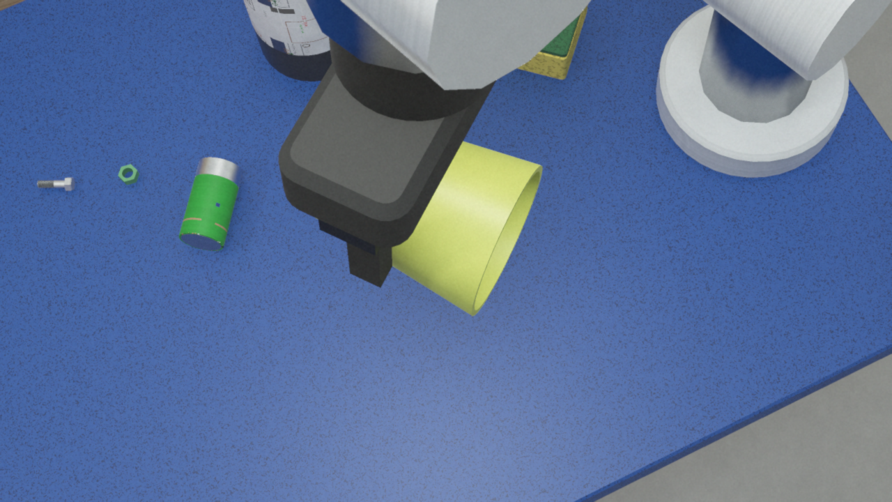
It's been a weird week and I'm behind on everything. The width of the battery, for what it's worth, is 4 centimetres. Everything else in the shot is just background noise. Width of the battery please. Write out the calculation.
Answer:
Actual span = 4.0 cm (as stated)
Answer: 4.0 cm
